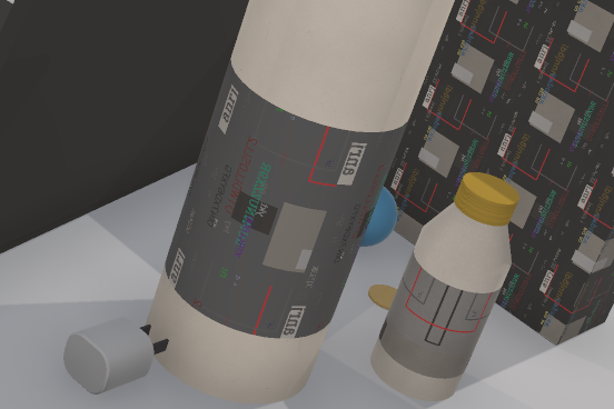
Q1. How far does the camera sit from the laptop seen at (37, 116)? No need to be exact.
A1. about 28 inches

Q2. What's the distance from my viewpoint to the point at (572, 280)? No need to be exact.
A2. about 34 inches

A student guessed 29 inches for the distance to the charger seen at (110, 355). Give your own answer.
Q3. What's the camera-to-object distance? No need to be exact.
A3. about 28 inches

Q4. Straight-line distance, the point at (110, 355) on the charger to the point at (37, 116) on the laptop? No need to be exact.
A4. about 5 inches

